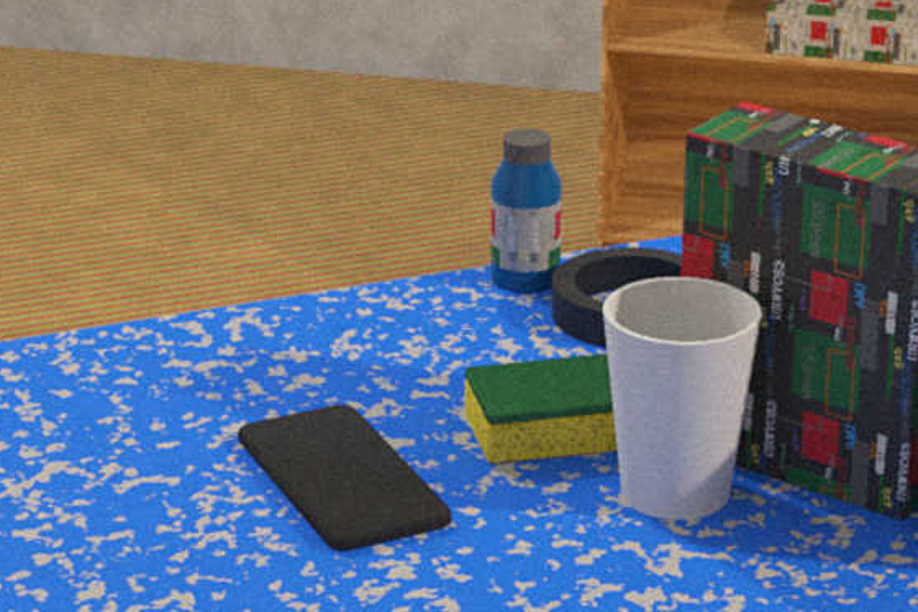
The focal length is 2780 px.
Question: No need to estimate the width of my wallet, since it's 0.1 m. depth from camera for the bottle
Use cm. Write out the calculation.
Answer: True size ~ 10.5 cm
Endpoints: (524, 293), (529, 129)
Apparent size = sqrt((529 - 524)**2 + (293 - 129)**2) = 164 px
Depth = focal length * true size / apparent size = 2780 * 10.5 / 164 = 178.0 cm
